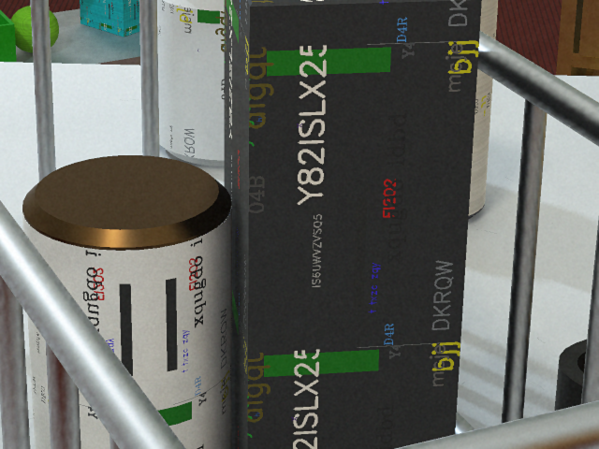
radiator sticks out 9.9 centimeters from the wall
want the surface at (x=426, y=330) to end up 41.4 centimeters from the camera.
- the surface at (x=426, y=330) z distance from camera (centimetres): 57.6
